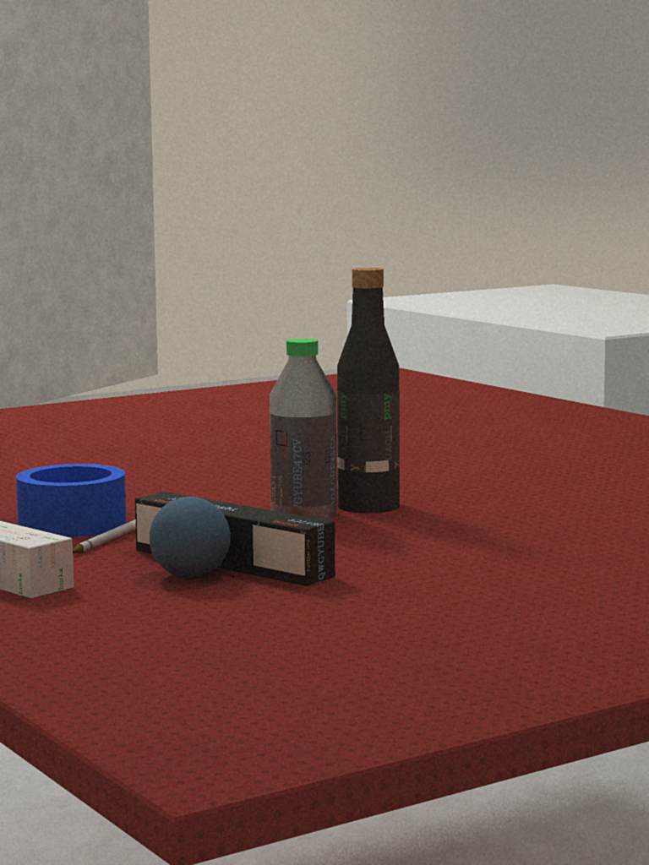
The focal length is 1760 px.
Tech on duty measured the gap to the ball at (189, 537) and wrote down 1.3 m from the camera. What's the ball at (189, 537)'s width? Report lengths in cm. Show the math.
Distance from the camera ~ 130.0 cm, as given
Opposite edges: (149, 537), (229, 537)
Span in pixels = 229 - 149 = 80 px
Physical span = distance from the camera * span in pixels / focal length = 130.0 * 80 / 1760 = 5.9 cm
